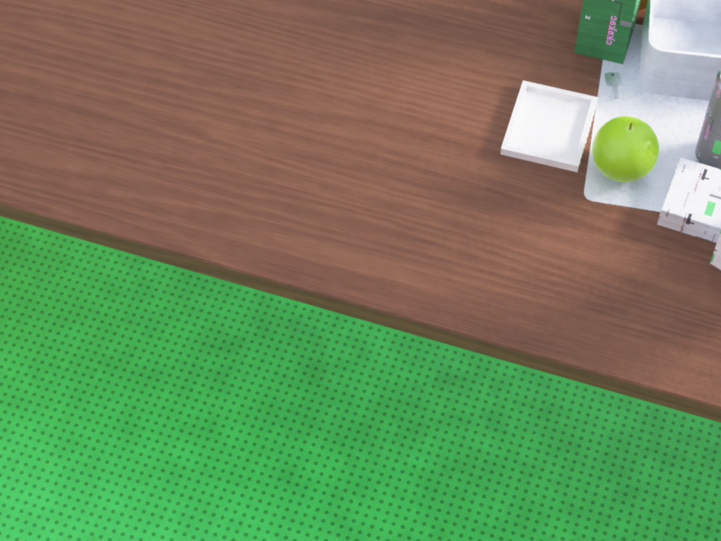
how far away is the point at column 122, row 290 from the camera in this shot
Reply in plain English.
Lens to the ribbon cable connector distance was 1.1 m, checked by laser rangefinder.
In camera coordinates, the point at column 122, row 290 has a depth of 2.42 m.
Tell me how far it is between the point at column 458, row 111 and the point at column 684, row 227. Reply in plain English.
The vector from the point at column 458, row 111 to the point at column 684, row 227 has a length of 0.31 m.
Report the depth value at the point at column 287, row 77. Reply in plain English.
The distance between the lens and the point at column 287, row 77 is 1.76 m.
